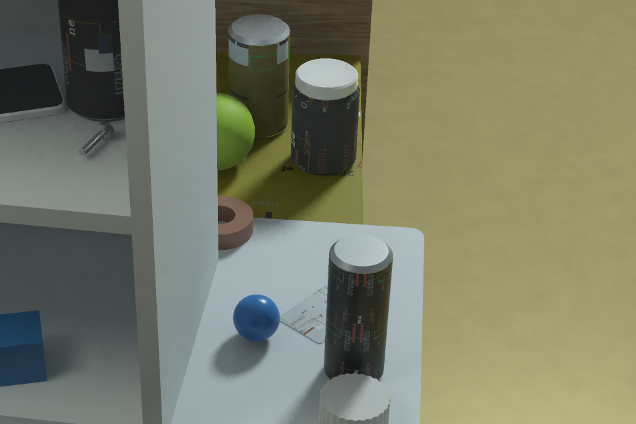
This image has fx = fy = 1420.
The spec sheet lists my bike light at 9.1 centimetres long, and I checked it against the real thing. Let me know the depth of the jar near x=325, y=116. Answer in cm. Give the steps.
Real span ≈ 12.1 cm
Opposite edges: (323, 175), (327, 58)
Span in pixels = sqrt((327 - 323)^2 + (175 - 58)^2) = 117 px
Depth = focal length * real span / span in pixels = 1420 * 12.1 / 117 = 146.9 cm
